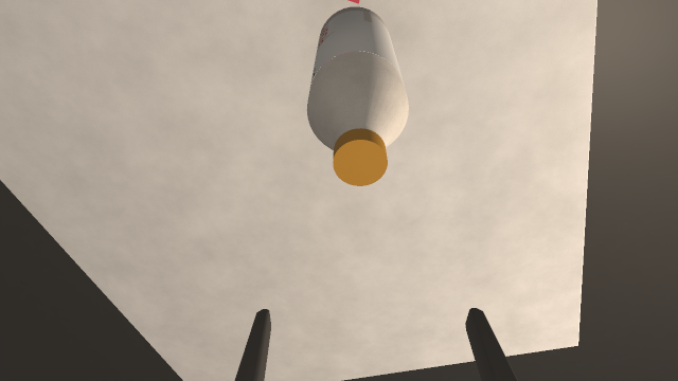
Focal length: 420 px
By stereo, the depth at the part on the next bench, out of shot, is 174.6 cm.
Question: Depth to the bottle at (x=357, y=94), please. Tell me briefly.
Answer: I'd say 25.4 cm.

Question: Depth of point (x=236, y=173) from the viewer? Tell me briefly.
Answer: Approximately 49.7 cm.

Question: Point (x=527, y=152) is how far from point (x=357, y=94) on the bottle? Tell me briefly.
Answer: approx 29.8 cm

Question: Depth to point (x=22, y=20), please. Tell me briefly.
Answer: The depth is 40 cm.

